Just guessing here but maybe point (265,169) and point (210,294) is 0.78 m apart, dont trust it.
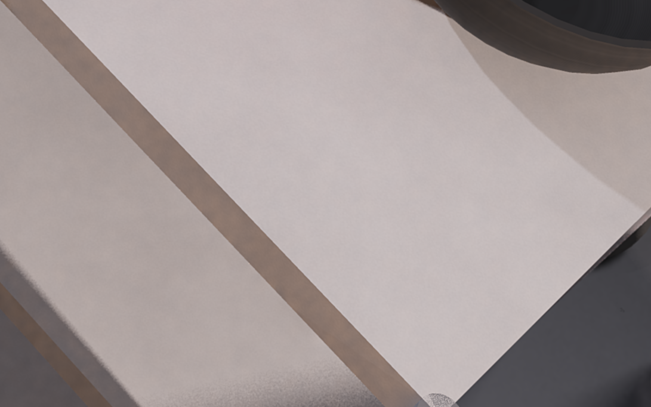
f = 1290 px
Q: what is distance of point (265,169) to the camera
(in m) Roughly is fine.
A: 0.36
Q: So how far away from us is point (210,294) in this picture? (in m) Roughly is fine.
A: 0.51
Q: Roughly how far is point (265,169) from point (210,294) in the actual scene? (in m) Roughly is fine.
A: 0.15
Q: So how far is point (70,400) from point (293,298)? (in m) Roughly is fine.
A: 0.29
